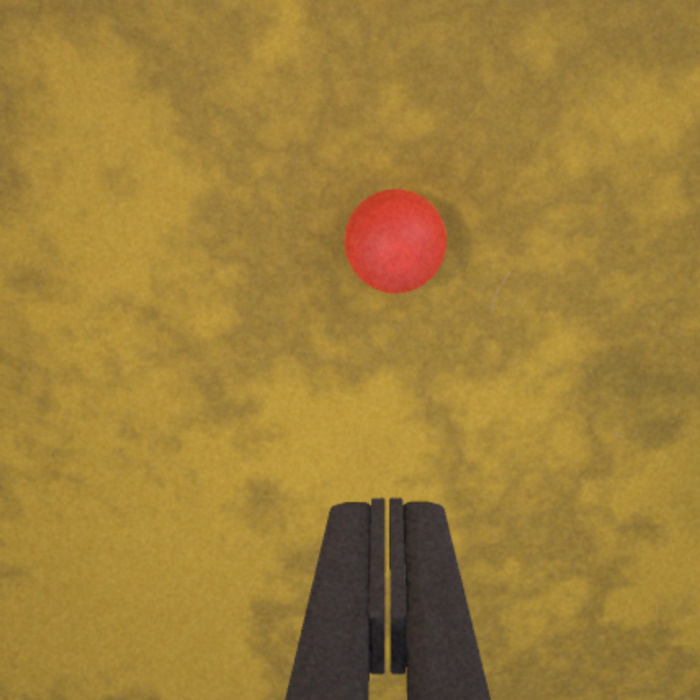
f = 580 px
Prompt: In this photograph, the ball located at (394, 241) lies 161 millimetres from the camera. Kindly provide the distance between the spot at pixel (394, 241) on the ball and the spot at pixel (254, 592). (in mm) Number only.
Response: 186

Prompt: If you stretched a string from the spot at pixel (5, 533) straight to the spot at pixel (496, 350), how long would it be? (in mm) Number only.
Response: 215

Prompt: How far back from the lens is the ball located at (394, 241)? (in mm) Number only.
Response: 161

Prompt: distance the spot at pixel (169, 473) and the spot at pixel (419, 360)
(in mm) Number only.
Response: 110

